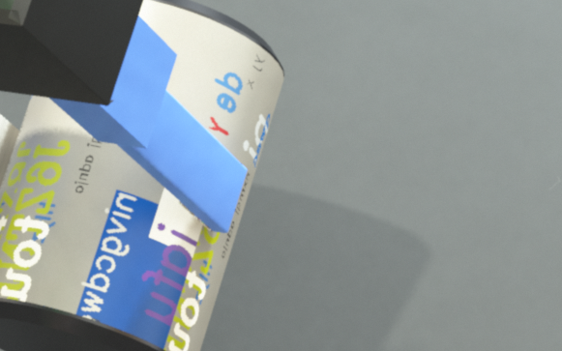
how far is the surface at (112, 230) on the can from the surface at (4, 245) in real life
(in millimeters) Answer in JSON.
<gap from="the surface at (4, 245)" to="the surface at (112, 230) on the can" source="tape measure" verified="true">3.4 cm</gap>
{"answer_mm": 34}

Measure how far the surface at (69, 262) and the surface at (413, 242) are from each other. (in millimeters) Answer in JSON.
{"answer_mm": 171}

